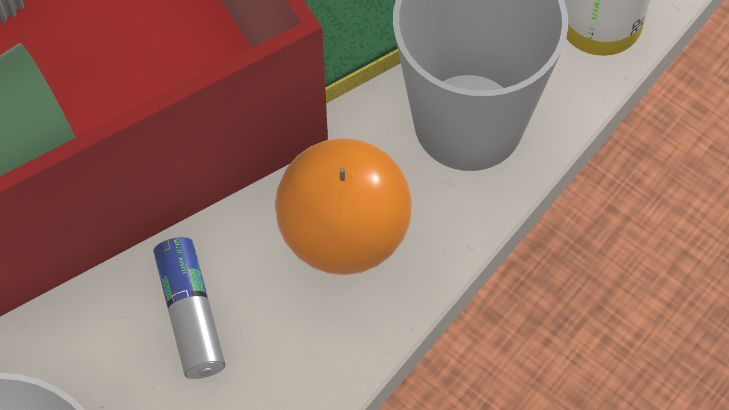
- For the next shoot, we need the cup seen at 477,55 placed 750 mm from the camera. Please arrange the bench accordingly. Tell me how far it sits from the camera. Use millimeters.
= 904
